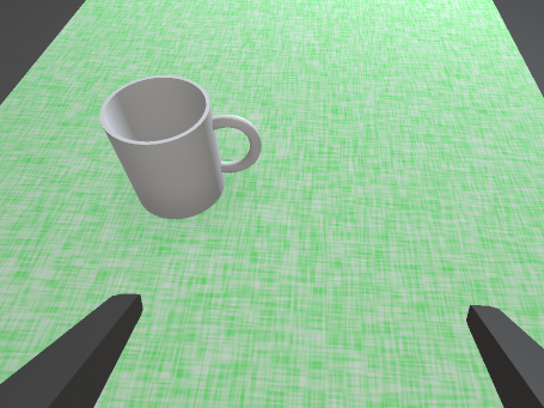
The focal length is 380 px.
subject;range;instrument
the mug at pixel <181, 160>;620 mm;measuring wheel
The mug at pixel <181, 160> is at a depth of 620 mm.
